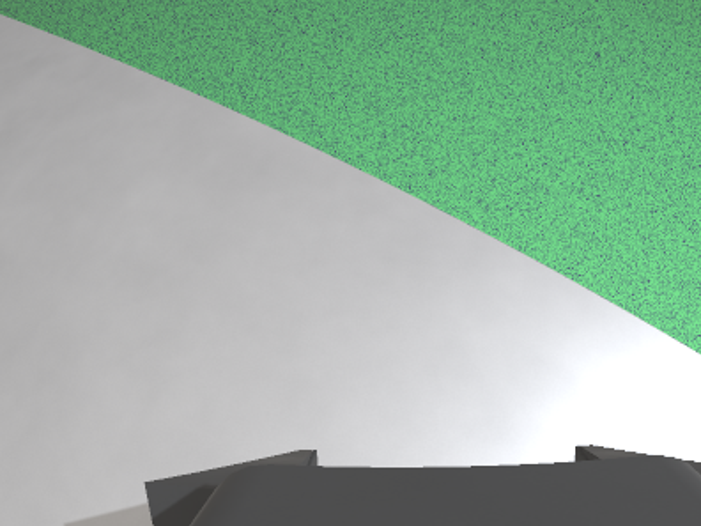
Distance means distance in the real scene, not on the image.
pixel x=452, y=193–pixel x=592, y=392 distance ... 1.254m.
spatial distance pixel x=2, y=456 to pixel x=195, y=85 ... 1.78m.
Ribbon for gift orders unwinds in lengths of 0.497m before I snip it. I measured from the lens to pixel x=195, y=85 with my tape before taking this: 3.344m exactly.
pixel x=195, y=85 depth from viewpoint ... 3.344m.
